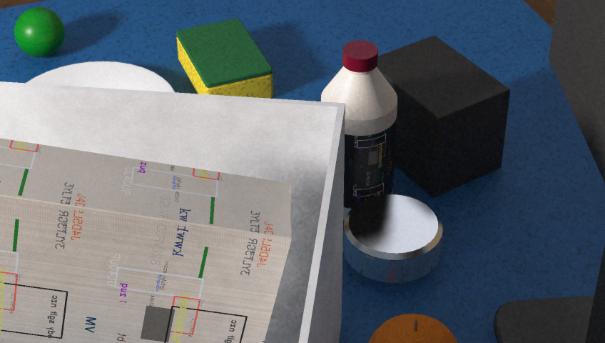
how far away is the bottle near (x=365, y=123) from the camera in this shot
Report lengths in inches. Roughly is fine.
40 in
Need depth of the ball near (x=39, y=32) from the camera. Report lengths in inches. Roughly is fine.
50 in
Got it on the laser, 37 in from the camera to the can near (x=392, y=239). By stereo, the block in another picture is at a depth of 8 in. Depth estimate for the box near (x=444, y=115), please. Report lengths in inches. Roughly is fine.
39 in
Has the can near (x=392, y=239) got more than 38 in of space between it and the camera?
No
